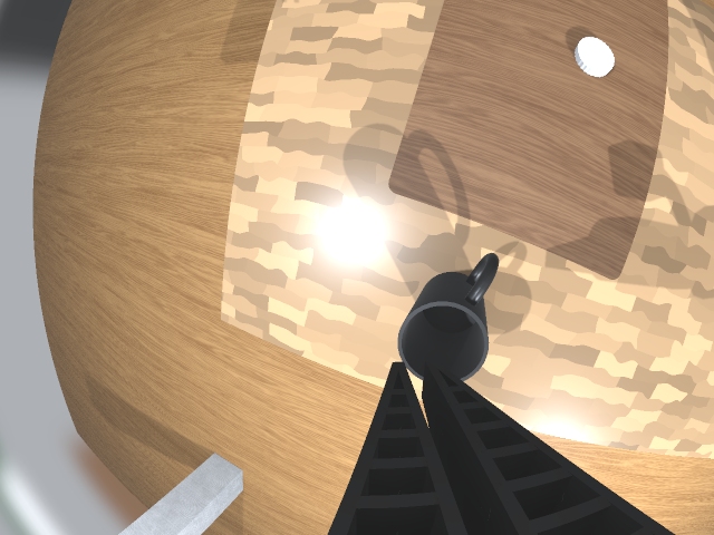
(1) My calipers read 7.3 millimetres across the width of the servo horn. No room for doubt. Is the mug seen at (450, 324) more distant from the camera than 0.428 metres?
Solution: No.
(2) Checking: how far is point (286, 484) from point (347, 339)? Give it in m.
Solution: ~1.655 metres.
